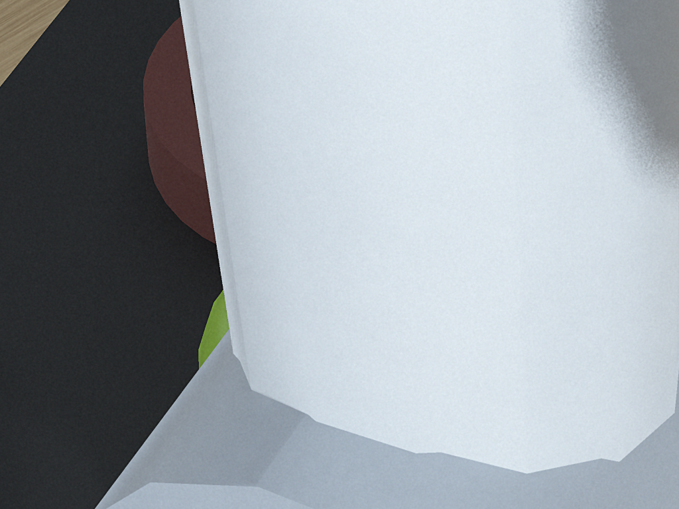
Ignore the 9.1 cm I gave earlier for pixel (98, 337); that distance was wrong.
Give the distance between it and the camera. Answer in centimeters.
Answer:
70.1 cm
